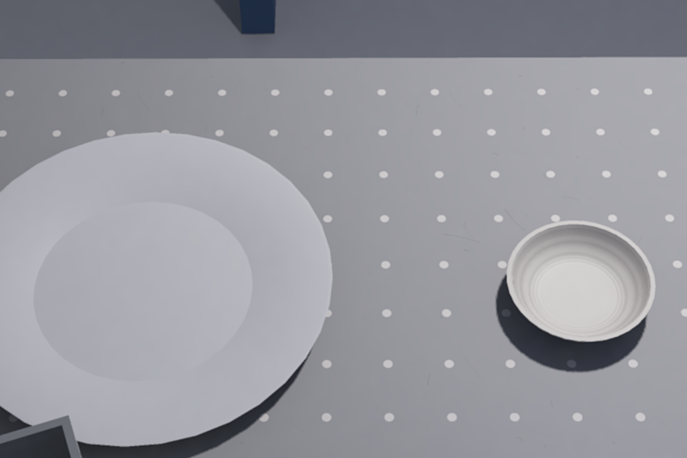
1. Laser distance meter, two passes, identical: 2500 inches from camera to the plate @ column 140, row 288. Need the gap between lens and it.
2500 inches can't be right. It looks like about 39.6 inches.
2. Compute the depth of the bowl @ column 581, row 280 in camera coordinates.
Roughly 39.7 inches from the viewpoint.
